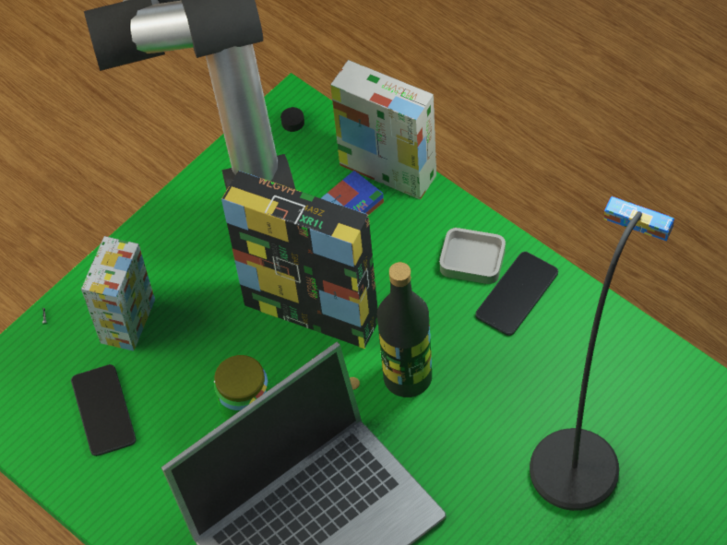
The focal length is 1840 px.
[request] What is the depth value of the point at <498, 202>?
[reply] Roughly 400 cm.
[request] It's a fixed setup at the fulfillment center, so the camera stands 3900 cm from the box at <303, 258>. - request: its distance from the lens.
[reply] About 271 cm, going by the photo. Is 3900 cm a typo?
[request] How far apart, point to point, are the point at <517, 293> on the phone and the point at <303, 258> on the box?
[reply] Roughly 38 cm.
